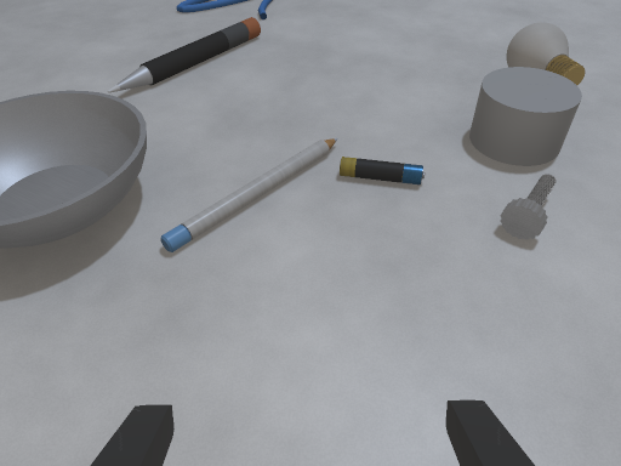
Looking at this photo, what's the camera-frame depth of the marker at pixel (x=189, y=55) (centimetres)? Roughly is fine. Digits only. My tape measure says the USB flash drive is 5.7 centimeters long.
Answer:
35
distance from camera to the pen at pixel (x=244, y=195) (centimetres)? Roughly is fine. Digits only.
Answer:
24
